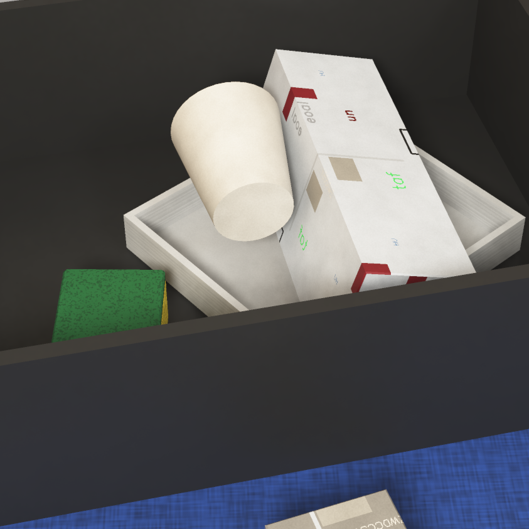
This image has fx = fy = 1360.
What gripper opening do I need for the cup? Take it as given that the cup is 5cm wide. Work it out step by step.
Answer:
Physical size = 5.0 cm (as stated)
No estimate is needed, so the answer is 5.0 cm.
